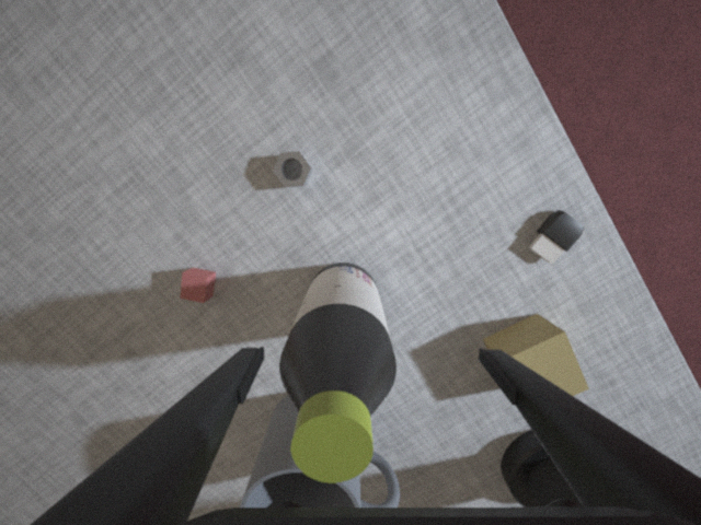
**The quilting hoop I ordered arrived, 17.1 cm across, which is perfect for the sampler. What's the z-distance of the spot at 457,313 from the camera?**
27.4 cm or so.

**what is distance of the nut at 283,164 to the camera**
Depth: 23.5 cm.

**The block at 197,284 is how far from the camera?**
25 cm or so.

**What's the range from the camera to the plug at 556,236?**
It's roughly 24.7 cm from the lens.

